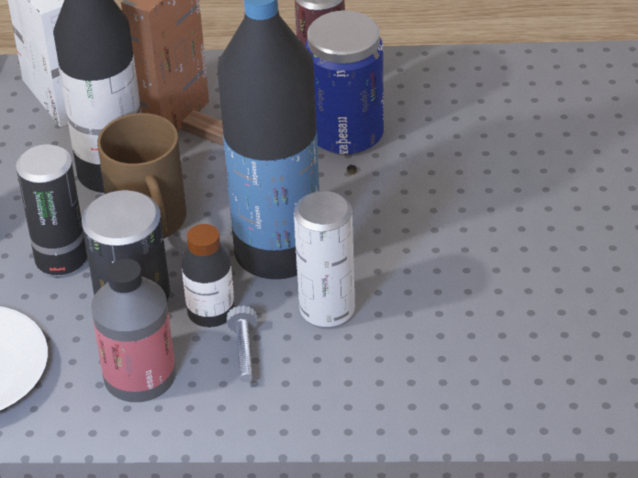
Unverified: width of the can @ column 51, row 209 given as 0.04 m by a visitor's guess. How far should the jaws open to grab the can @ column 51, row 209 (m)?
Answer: 0.05 m
